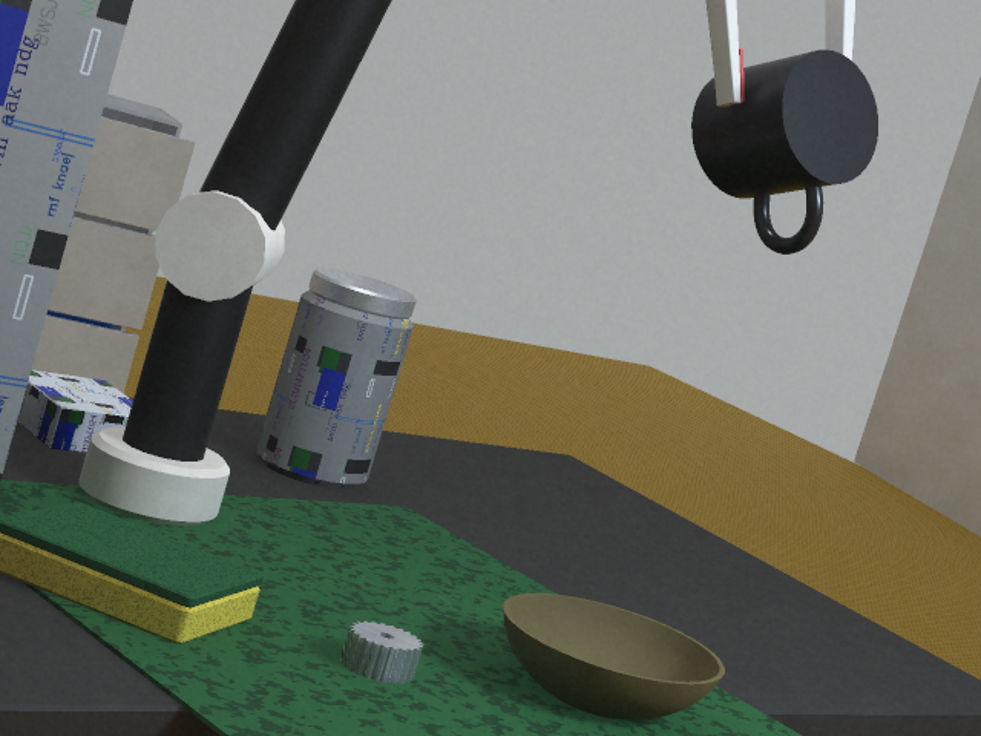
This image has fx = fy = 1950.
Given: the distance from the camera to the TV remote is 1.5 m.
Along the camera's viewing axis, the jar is 1.32 m out.
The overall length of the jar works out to 0.144 m.
